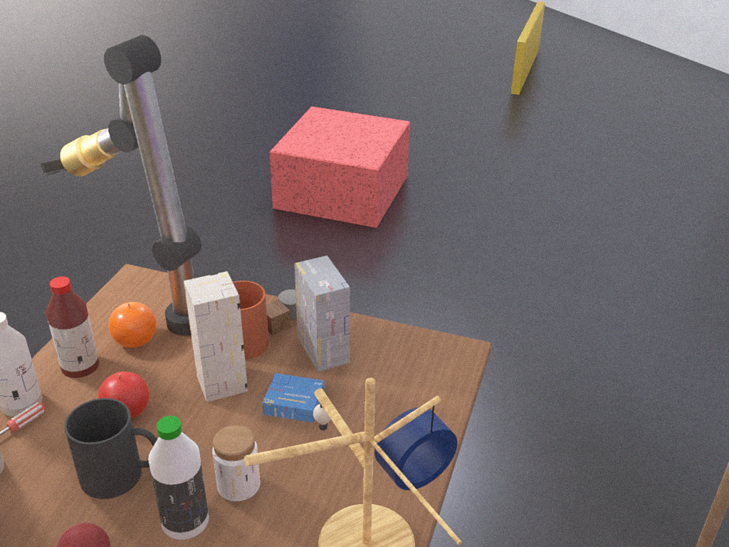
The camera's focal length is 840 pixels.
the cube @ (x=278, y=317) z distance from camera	1.48 m.
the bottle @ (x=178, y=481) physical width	0.06 m.
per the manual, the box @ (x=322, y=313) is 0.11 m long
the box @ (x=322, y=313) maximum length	0.11 m.
